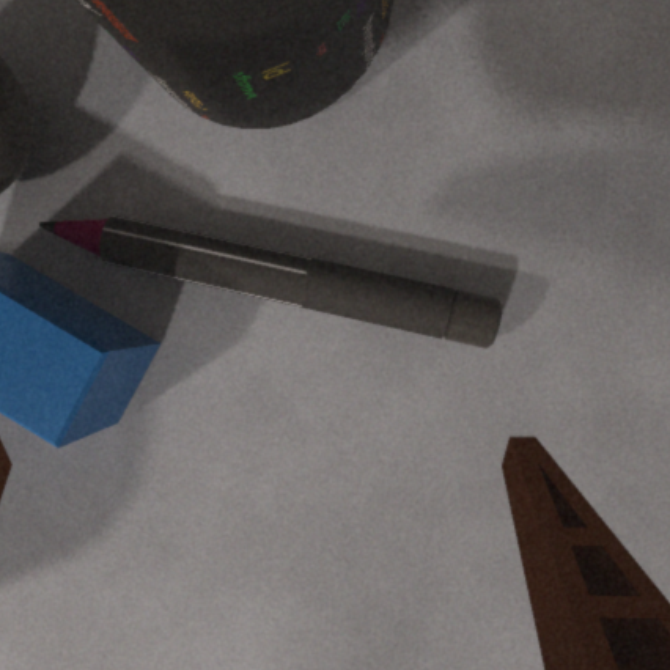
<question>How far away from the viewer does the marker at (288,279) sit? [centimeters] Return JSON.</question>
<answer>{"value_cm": 16.5}</answer>
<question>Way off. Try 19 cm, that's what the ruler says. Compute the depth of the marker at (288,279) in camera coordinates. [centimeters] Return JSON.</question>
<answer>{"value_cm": 19}</answer>
